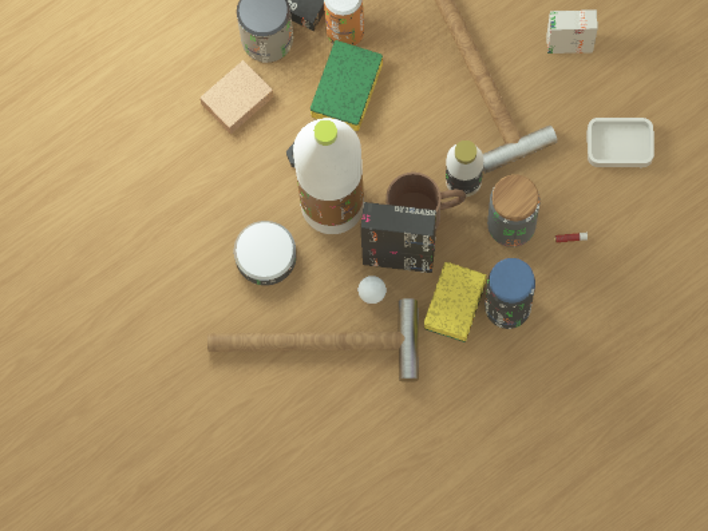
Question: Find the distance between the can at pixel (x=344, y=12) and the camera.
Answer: 11 feet

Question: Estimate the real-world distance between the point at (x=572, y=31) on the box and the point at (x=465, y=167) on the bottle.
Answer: 0.8 feet

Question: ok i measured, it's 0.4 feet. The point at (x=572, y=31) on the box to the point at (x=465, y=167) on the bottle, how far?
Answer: 0.4 feet

